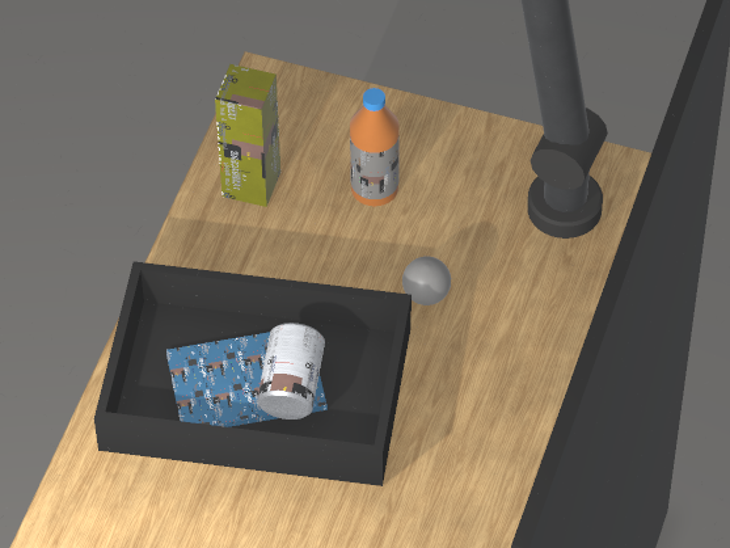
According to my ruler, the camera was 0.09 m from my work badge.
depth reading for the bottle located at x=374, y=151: 4.16 m
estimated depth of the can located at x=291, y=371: 3.99 m
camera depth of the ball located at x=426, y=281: 4.11 m
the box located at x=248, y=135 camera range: 4.14 m
